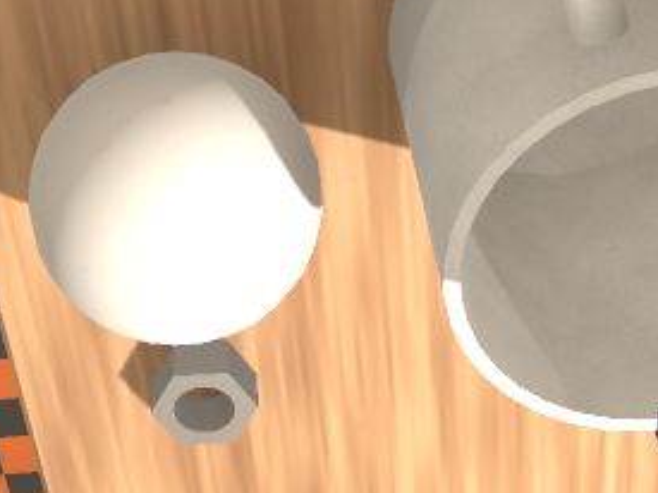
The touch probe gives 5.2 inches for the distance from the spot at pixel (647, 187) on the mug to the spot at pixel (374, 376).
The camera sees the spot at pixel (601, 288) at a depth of 16.3 inches.
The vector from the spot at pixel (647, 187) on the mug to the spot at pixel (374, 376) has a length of 5.2 inches.
